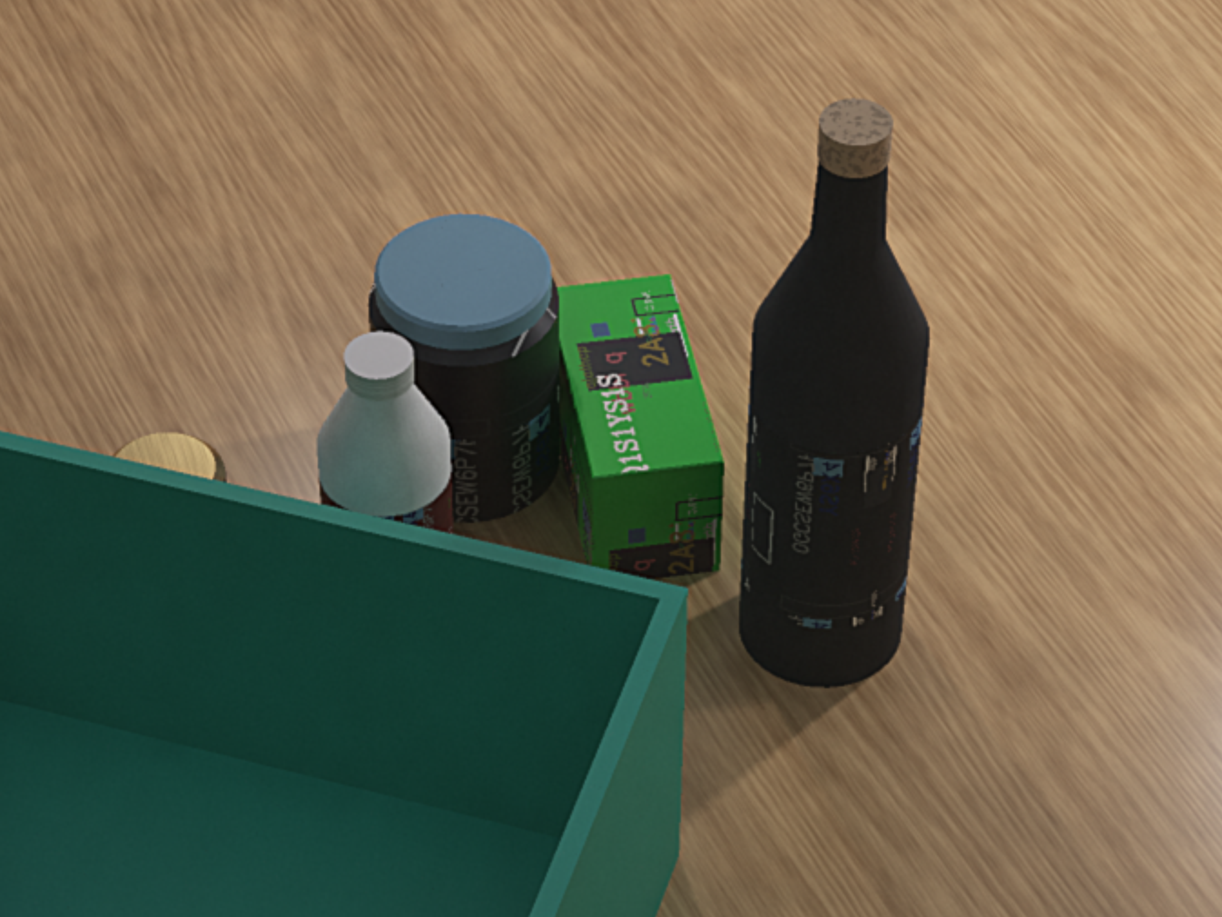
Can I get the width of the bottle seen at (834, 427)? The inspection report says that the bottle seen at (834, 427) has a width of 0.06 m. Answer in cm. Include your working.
Actual size = 6.0 cm (from the question)
So the width is 6.0 cm.
